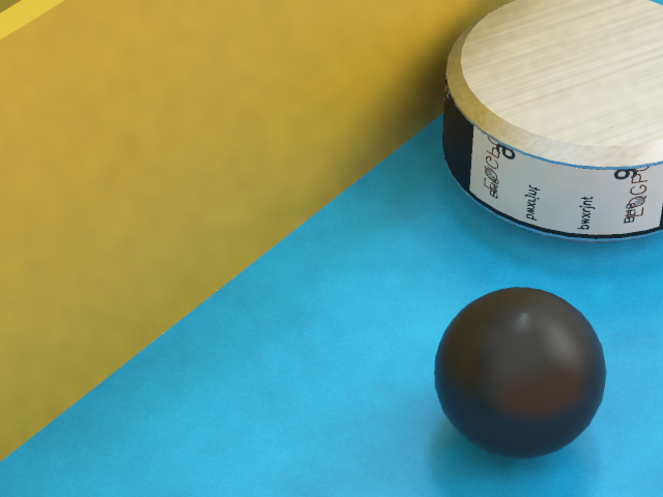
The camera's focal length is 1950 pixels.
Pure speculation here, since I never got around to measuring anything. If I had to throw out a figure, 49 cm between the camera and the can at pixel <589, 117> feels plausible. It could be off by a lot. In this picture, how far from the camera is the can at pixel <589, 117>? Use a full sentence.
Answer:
The z-distance from the camera to the can at pixel <589, 117> is 54 cm.
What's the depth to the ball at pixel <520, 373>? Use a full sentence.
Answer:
The depth of the ball at pixel <520, 373> is 47 cm.
